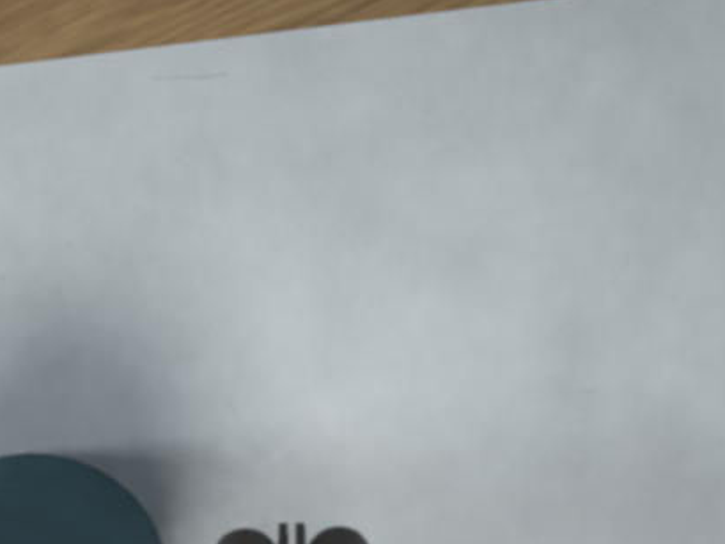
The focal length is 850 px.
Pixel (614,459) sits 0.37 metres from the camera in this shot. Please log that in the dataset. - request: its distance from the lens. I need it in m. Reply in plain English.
From what you told me, 0.37 metres.
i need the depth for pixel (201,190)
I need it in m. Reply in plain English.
It's 0.33 metres away.
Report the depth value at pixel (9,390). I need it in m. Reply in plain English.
The depth is 0.34 metres.
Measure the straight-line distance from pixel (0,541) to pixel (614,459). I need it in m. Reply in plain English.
0.25 metres
